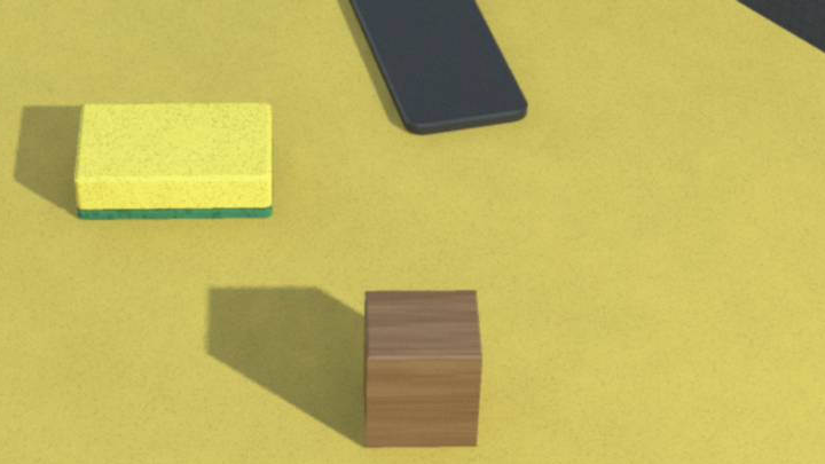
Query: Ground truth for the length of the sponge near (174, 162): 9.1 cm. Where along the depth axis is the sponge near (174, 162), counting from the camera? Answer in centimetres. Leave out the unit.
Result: 100.5
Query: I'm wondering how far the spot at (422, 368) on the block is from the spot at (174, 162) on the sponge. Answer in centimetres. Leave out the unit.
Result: 19.8
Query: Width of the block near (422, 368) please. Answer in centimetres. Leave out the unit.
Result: 4.8
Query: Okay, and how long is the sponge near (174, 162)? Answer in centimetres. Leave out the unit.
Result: 9.1
